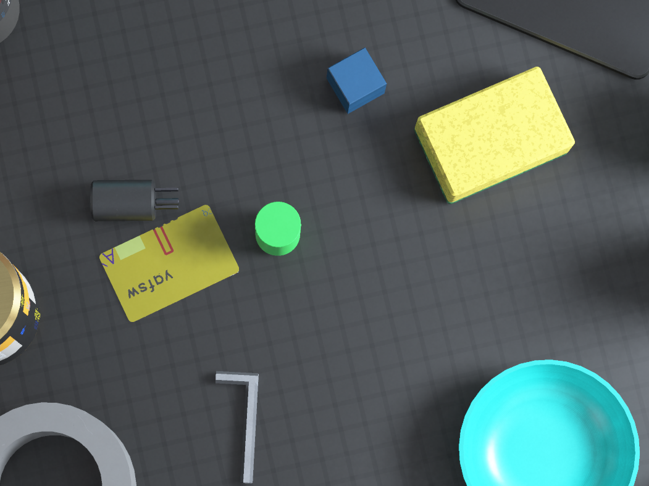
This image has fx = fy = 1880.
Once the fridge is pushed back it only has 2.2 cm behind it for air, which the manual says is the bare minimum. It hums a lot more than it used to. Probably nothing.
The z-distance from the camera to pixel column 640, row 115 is 135 cm.
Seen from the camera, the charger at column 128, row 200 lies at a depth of 131 cm.
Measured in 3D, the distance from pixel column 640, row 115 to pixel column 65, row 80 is 41 cm.
